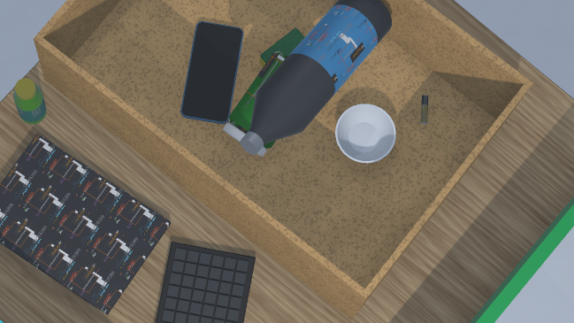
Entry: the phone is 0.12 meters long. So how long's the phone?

0.12 meters

